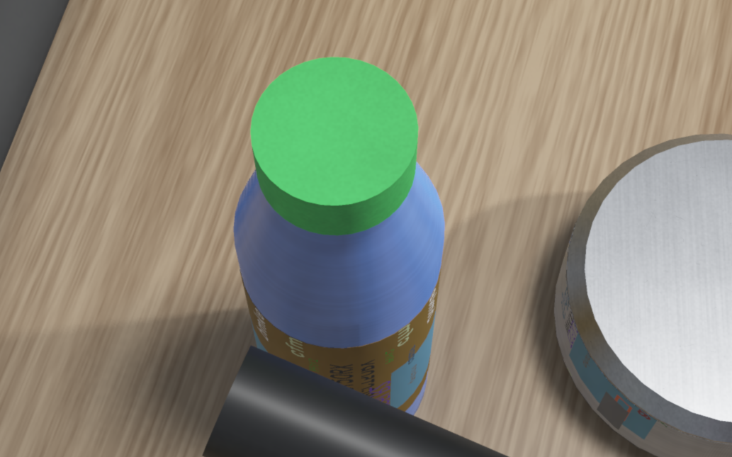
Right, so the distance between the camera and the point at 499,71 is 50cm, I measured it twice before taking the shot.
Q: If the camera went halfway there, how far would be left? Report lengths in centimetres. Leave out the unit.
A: 25
